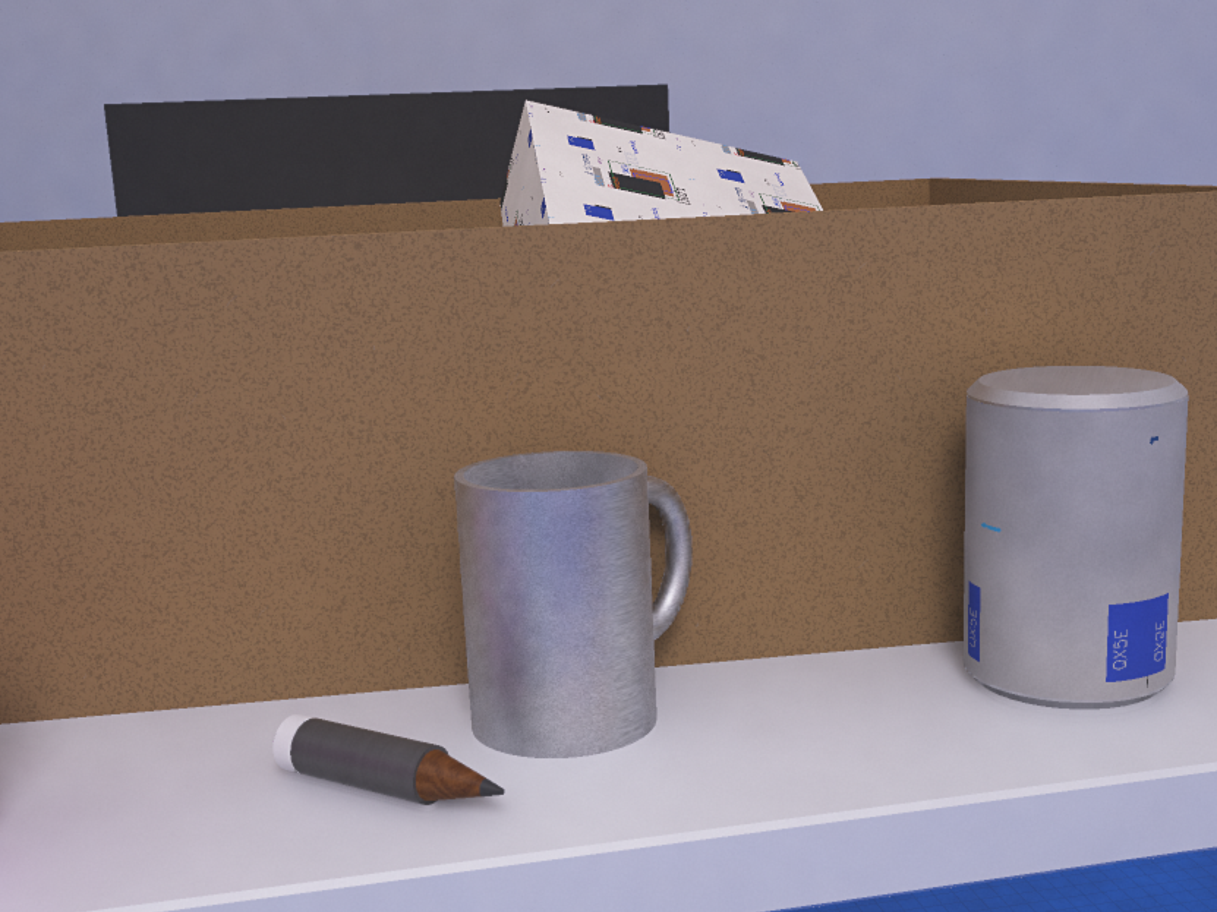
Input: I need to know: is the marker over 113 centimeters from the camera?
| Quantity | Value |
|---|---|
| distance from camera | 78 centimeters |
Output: no
